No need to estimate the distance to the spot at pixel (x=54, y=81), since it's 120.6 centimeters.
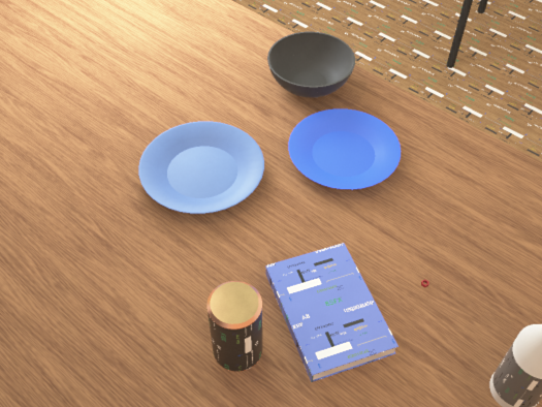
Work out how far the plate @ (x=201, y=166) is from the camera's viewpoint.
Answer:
~106.6 centimeters.
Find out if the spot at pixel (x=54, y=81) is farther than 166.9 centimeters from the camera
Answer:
No.
